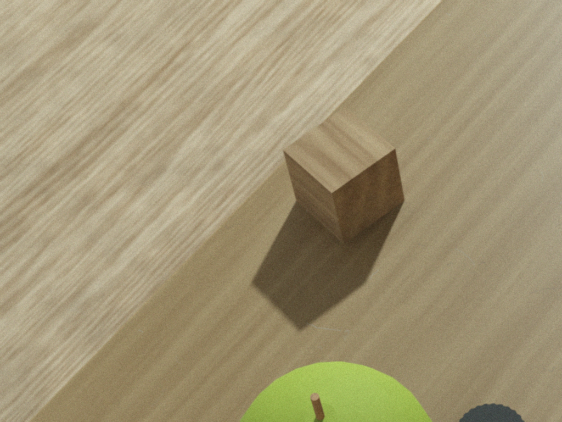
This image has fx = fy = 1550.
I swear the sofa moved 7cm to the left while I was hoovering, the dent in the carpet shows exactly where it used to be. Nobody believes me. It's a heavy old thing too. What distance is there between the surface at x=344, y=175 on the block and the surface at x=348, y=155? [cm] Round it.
1cm
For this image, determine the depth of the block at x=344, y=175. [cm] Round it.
52cm
